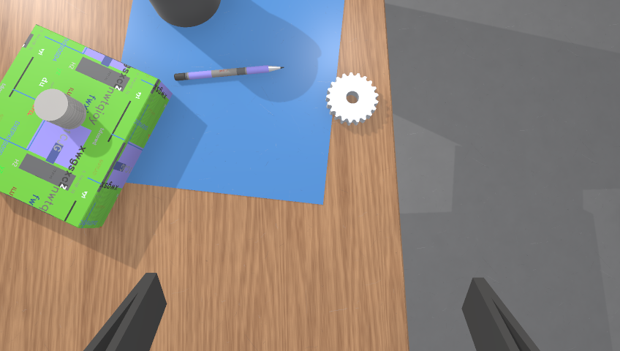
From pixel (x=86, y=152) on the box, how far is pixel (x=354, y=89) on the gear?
296 mm
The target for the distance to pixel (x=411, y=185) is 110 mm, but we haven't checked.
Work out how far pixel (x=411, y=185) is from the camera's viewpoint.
1198 mm
